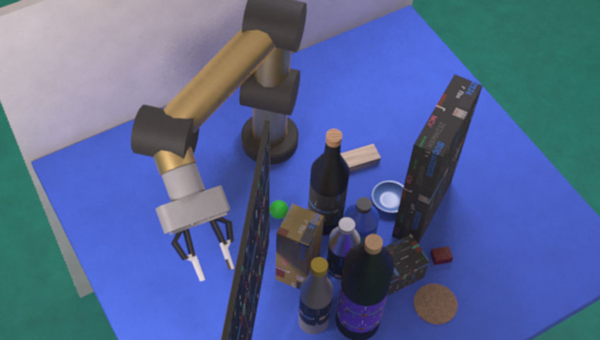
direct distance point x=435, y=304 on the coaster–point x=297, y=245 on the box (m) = 0.33
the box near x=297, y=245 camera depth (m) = 1.59
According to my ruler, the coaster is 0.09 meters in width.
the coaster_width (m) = 0.09
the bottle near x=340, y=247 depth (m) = 1.69
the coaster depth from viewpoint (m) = 1.78
